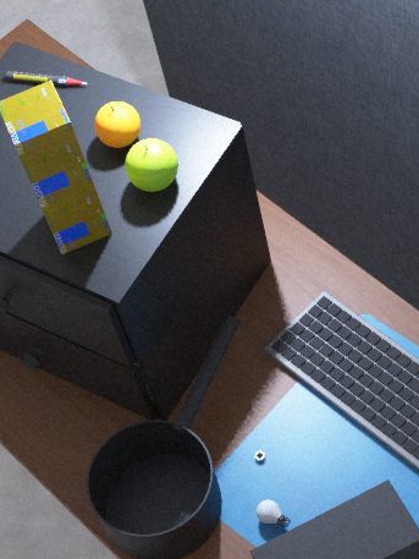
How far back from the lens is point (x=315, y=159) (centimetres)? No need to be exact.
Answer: That's 258cm.
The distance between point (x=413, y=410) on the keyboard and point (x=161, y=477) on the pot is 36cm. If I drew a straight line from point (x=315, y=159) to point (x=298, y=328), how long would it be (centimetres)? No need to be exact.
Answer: 62cm
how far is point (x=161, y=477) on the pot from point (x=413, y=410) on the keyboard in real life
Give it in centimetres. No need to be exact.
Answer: The stated value is 36cm.
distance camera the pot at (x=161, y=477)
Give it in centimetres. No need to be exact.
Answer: That's 196cm.
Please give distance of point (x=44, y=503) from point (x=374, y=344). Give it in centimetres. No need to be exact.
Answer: Straight line: 122cm.
